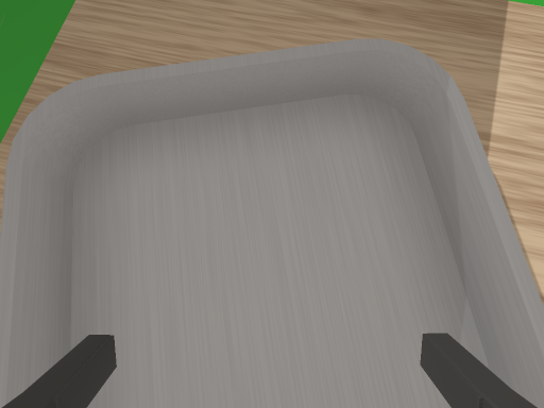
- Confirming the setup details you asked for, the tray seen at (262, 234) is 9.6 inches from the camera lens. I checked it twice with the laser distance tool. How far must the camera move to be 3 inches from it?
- 6.6 inches
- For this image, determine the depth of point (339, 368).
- 8.6 inches
